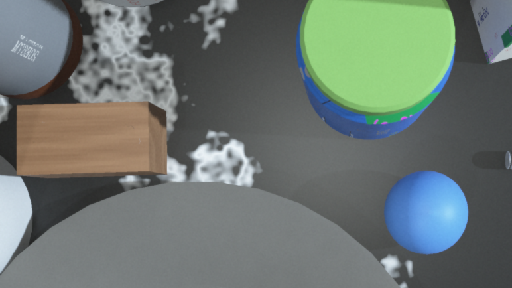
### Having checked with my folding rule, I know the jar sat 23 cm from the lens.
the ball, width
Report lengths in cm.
3.3 cm

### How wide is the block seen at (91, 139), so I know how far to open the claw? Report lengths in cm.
2.9 cm

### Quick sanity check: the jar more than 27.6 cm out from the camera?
nope

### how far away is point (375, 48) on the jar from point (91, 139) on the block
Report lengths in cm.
12.2 cm

